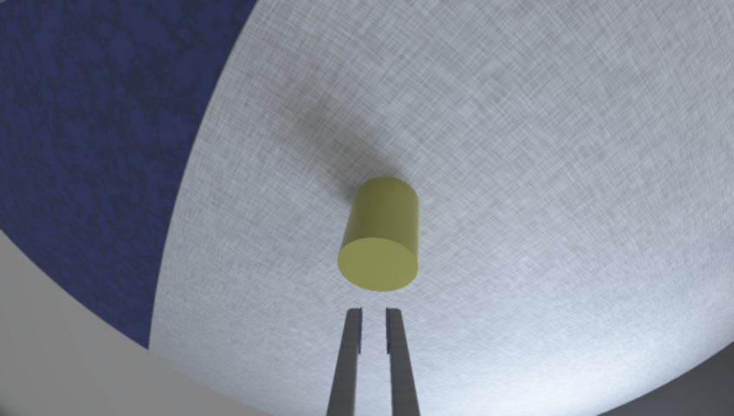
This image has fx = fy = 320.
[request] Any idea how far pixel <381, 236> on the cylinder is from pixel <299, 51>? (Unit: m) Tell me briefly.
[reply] About 0.122 m.
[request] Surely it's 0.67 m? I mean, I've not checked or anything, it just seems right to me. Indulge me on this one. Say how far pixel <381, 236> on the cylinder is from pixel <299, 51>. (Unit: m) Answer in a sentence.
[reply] I get 0.122 m.
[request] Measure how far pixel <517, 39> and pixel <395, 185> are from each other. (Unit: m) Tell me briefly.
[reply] Estimated: 0.125 m.
